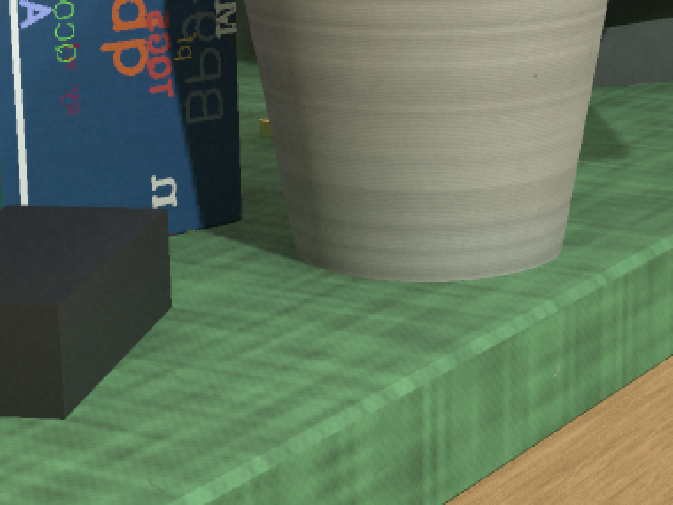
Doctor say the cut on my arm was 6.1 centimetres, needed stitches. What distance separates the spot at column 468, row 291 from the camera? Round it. About 44 centimetres.
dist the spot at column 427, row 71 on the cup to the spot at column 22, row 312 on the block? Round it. Around 11 centimetres, point to point.
